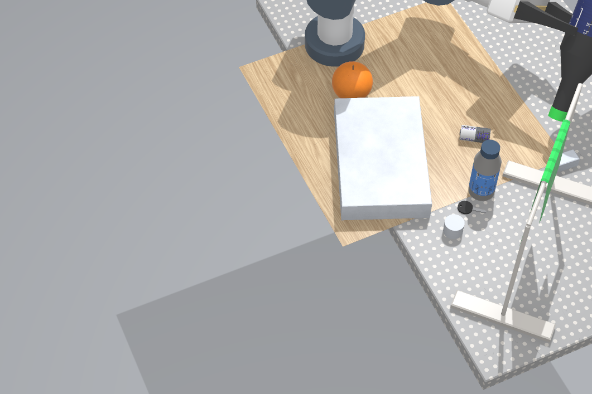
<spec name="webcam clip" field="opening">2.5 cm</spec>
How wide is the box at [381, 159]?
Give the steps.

Depth ≈ 198.7 cm
Edge pixels: (337, 161), (425, 155)
Size in pixels = √((425 − 337)² + (161 − 155)²) = 88 px
Focal length ≈ 1200 px
Real size = depth × size in pixels ÷ focal length = 198.7 × 88 ÷ 1200 = 14.6 cm
